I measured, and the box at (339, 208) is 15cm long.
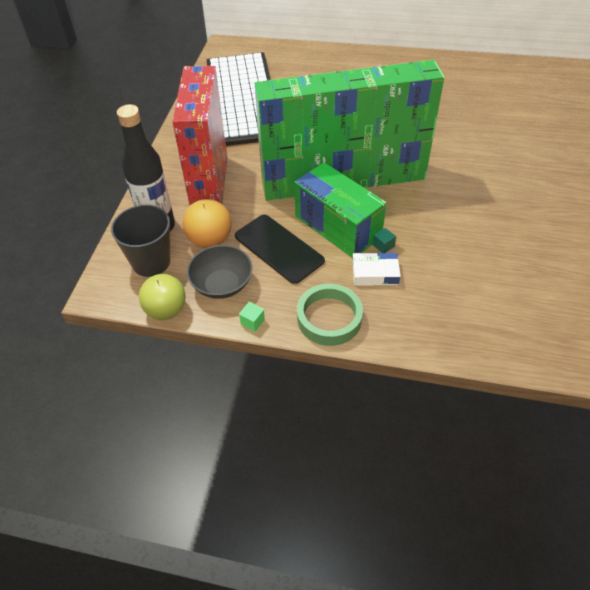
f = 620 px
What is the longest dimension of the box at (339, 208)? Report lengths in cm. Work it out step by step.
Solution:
Physical size: about 15.0 cm, as given
So the length is 15.0 cm.
